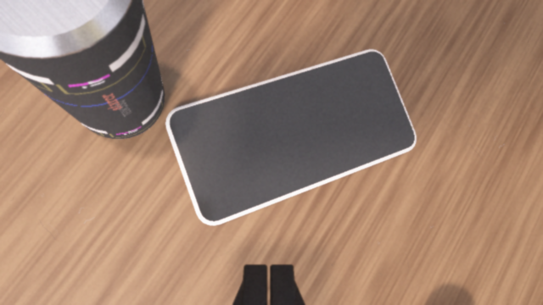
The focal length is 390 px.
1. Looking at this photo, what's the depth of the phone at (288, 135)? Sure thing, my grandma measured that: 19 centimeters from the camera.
19 centimeters
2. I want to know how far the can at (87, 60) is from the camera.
9 centimeters
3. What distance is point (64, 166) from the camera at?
17 centimeters
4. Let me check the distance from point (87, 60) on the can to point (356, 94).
14 centimeters
